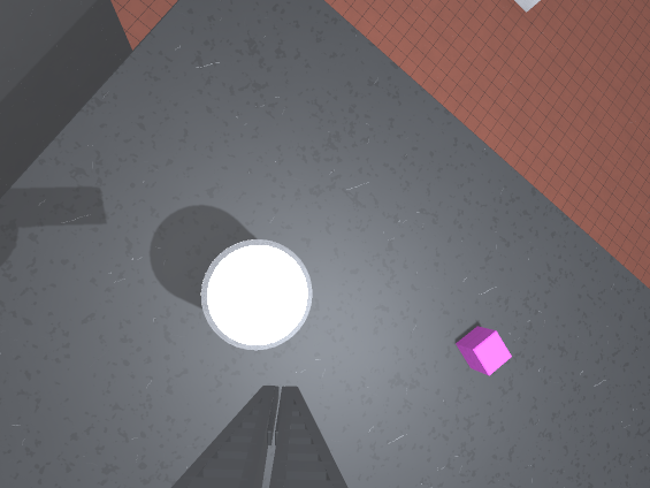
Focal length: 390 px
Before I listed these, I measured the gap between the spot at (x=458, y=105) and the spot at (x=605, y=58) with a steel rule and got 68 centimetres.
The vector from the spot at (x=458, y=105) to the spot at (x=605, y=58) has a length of 68 centimetres.
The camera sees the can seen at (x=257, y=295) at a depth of 25 centimetres.
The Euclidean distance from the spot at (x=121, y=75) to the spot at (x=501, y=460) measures 53 centimetres.
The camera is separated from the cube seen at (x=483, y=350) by 38 centimetres.
